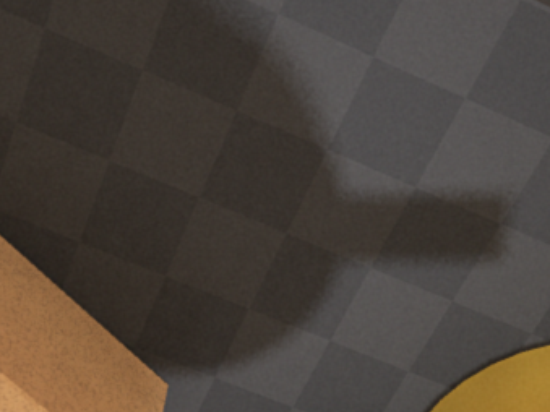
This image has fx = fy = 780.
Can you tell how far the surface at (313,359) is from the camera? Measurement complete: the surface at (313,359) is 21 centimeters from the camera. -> That's 21 centimeters.
